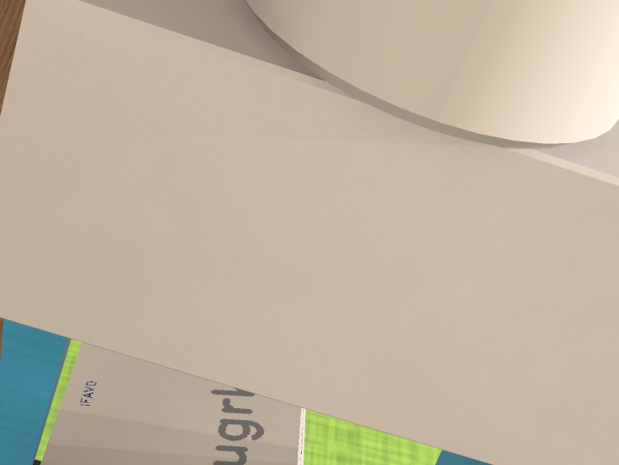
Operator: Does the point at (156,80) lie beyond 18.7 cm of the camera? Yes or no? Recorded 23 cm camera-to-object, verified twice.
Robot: Yes.
